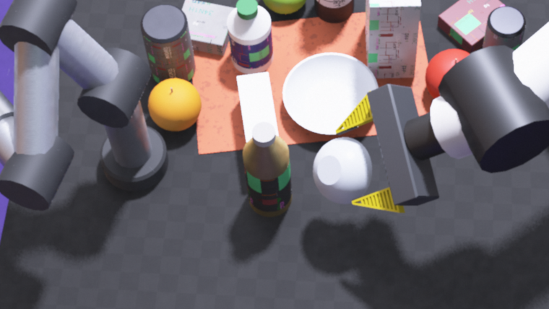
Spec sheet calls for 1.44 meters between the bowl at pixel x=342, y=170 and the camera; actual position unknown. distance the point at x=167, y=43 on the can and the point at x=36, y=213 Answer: 0.3 meters
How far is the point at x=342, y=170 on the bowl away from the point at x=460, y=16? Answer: 0.39 meters
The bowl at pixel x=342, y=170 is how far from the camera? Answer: 1.66 meters
